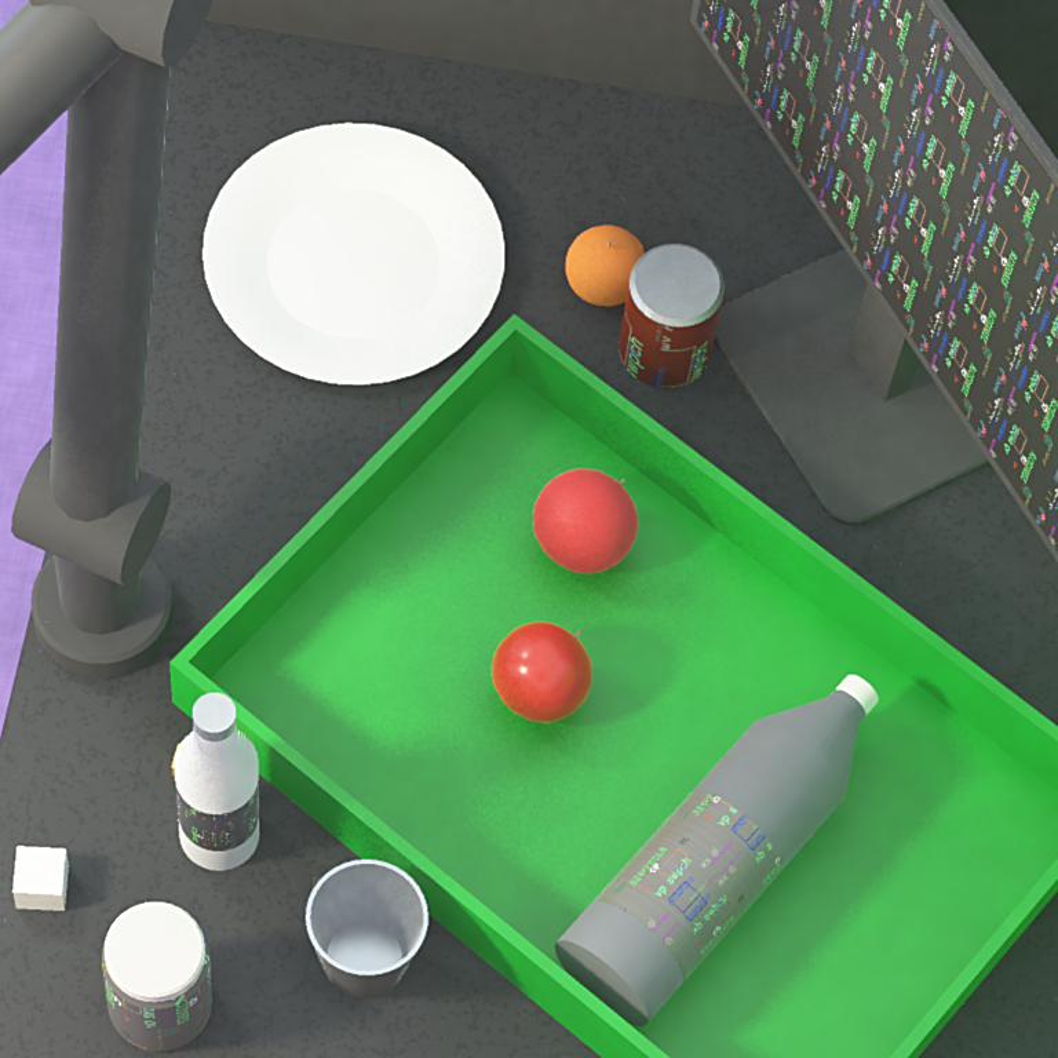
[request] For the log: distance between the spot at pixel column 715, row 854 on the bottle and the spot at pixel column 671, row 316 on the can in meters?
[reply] 0.44
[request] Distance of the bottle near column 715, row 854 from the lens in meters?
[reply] 2.61
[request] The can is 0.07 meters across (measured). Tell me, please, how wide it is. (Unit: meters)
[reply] 0.07
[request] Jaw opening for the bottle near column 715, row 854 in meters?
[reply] 0.09
